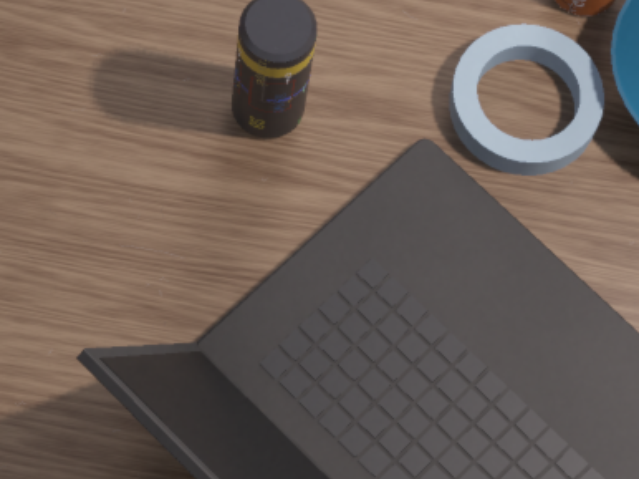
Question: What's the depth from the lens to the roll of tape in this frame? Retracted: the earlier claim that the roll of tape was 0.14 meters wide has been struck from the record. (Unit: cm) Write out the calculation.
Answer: True size ≈ 11.0 cm
Edge pixels: (455, 69), (595, 129)
Size in pixels = √((595 − 455)² + (129 − 69)²) = 152 px
Focal length ≈ 2340 px
Depth = focal length × true size ÷ size in pixels = 2340 × 11.0 ÷ 152 = 169.3 cm
